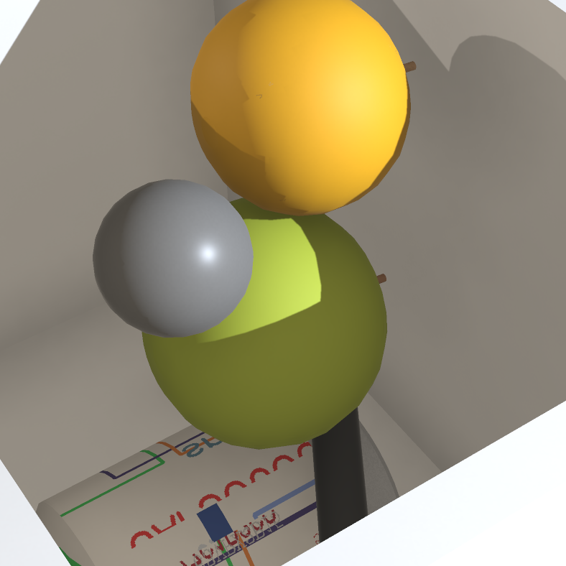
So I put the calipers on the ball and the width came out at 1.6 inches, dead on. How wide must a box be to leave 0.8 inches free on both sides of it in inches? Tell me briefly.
It works out to 3.2 inches.
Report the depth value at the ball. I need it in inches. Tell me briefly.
Depth: 13.7 inches.
